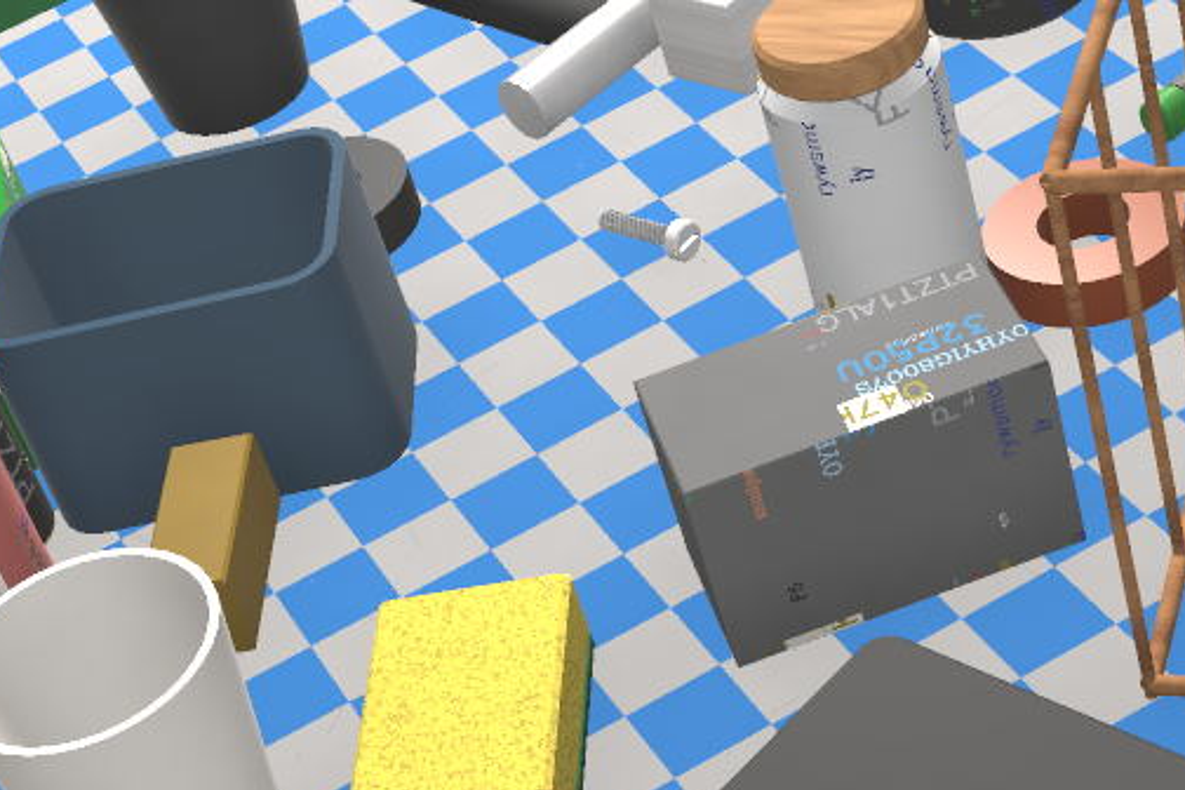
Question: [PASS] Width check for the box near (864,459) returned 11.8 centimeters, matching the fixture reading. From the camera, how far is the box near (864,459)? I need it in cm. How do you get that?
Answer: Real span ≈ 11.8 cm (as stated)
Edge pixels: (681, 526), (1054, 389)
Apparent span = √((1054 - 681)² + (526 - 389)²) = 397 px
Focal length ≈ 3040 px
Depth = focal length · real span / apparent span = 3040 · 11.8 / 397 = 90.4 cm
